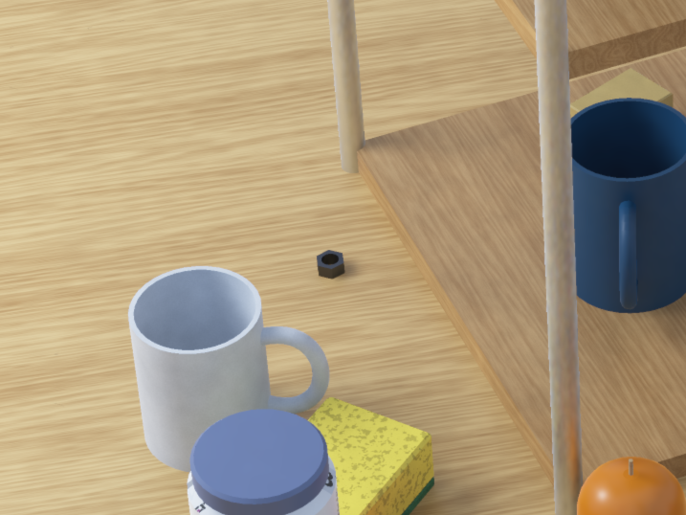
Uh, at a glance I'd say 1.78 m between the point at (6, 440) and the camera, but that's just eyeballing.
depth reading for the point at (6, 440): 2.16 m
